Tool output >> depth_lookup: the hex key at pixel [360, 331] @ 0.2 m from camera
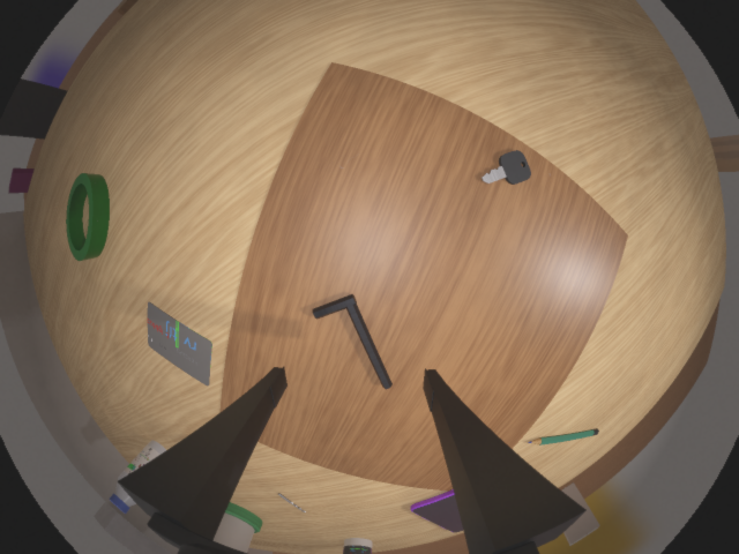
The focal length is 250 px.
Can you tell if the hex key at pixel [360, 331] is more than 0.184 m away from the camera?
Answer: yes
